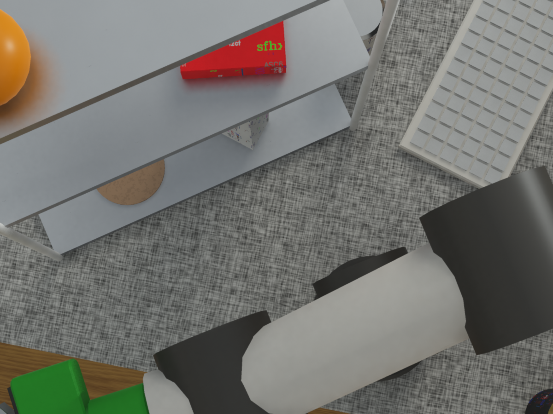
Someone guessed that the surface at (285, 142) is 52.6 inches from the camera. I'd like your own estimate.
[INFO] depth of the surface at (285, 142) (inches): 55.4
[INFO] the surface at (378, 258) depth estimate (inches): 49.4
